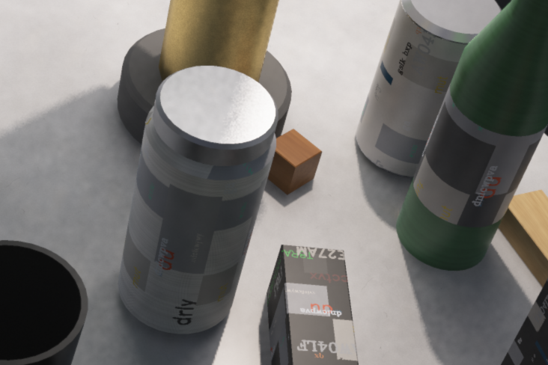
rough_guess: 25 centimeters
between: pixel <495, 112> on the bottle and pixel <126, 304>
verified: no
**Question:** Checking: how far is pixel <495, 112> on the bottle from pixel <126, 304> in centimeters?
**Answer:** 22.9

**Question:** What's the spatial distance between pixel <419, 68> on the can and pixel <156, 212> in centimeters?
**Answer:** 21.4

